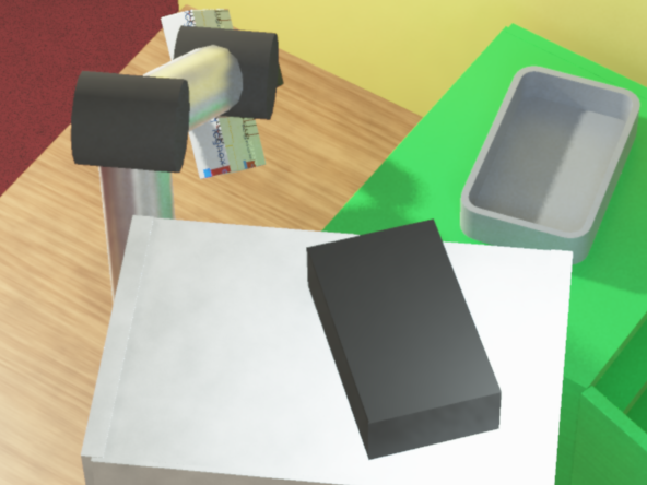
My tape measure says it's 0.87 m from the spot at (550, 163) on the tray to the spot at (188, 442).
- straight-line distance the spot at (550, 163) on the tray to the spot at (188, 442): 0.87 m
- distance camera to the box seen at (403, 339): 1.72 m
